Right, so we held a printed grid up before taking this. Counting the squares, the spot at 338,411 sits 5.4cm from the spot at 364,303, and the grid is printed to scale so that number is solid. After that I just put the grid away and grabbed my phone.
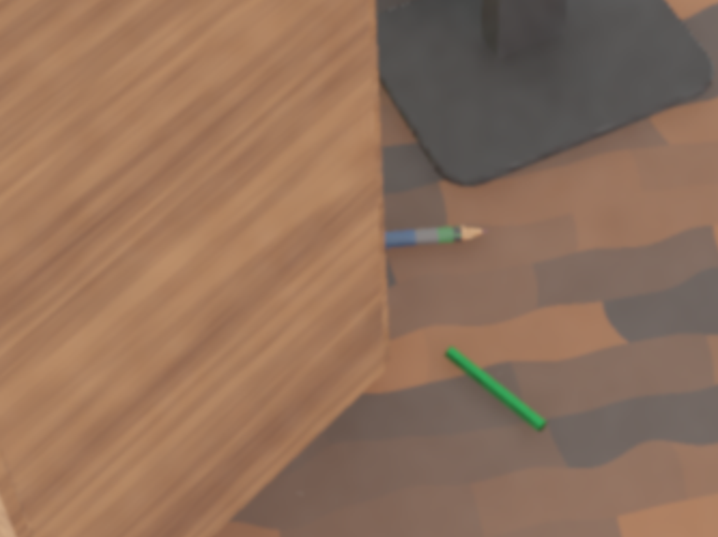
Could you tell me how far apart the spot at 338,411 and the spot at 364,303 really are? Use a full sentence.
Taking depth into account, the spot at 338,411 and the spot at 364,303 are 5.4cm apart.
